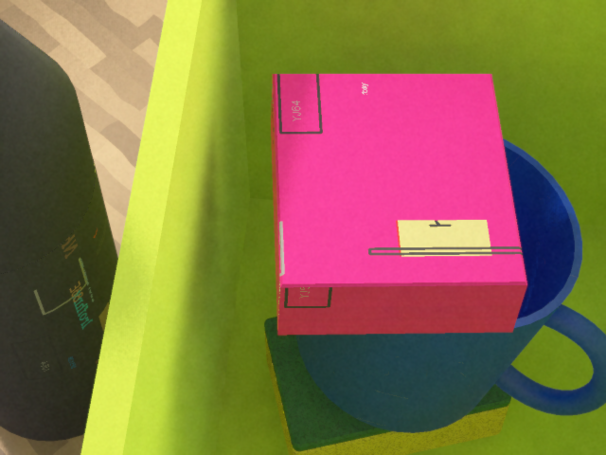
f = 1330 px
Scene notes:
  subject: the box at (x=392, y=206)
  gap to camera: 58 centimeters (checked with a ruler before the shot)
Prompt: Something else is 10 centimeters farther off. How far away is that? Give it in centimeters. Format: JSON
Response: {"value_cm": 68}

